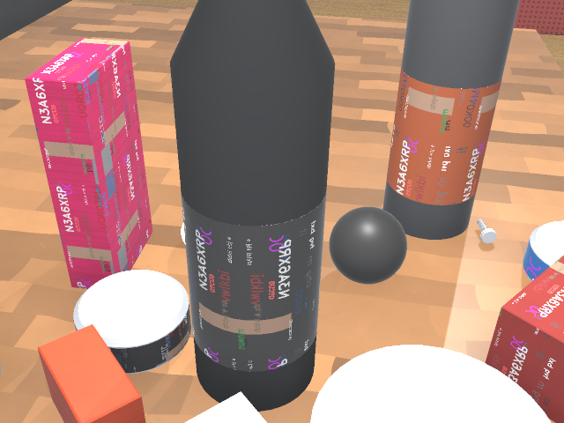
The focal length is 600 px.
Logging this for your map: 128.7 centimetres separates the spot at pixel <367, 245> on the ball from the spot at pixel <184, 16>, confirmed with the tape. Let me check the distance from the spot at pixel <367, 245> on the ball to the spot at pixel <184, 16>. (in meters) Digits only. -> 1.287
